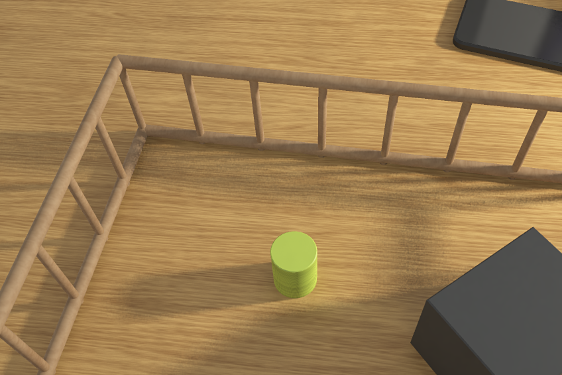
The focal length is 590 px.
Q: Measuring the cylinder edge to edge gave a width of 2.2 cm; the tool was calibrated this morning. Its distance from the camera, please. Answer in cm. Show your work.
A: Physical size = 2.2 cm (your figure)
Opposite edges: (272, 264), (316, 264)
Size in pixels = 316 − 272 = 44 px
Distance from the camera = focal length × physical size / size in pixels = 590 × 2.2 / 44 = 29.5 cm
